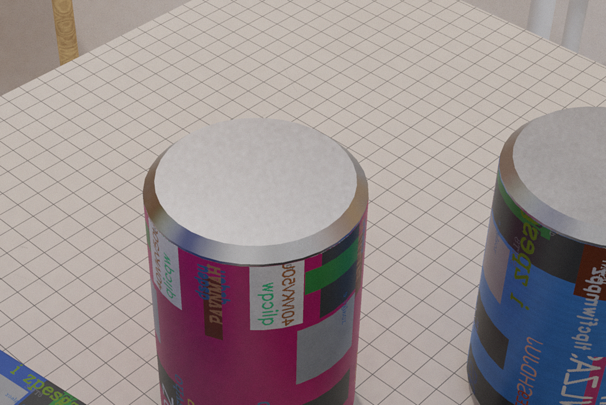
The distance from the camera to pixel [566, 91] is 0.621m.
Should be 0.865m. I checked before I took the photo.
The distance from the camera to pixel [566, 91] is 0.865m.
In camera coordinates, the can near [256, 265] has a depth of 0.505m.
